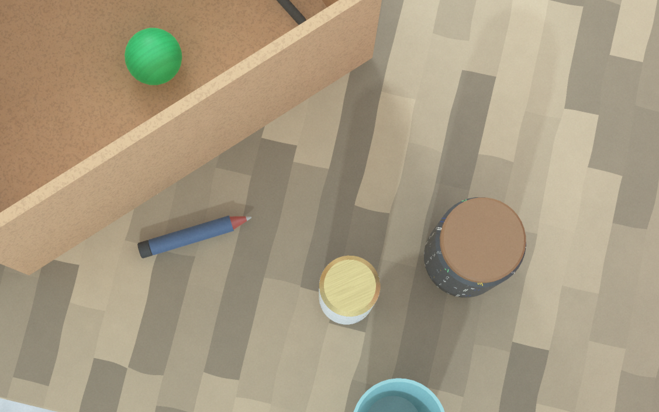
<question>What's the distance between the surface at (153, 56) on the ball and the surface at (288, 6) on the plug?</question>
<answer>14.9cm.</answer>
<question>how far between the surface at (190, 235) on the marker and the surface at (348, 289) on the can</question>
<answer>20cm.</answer>
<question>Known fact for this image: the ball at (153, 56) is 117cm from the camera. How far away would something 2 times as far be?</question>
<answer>234cm.</answer>
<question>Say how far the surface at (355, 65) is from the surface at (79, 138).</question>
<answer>28.2cm.</answer>
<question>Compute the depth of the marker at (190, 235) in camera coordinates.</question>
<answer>118.6cm.</answer>
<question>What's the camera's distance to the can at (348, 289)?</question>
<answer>106.1cm.</answer>
